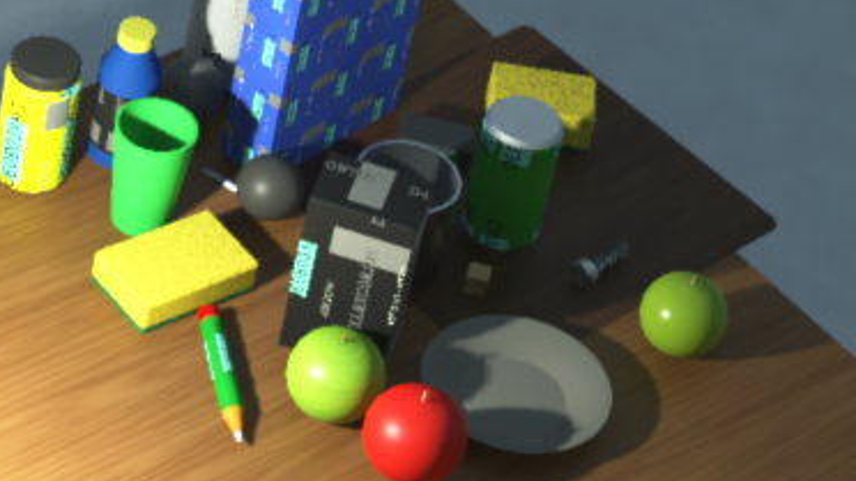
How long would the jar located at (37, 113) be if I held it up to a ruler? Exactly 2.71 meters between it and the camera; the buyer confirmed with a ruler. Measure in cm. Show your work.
Distance from the camera ≈ 271.0 cm (given)
Opposite edges: (24, 190), (50, 38)
Size in pixels = sqrt((50 - 24)^2 + (190 - 38)^2) = 154 px
Focal length ≈ 4500 px
Real size = distance from the camera * size in pixels / focal length = 271.0 * 154 / 4500 = 9.3 cm
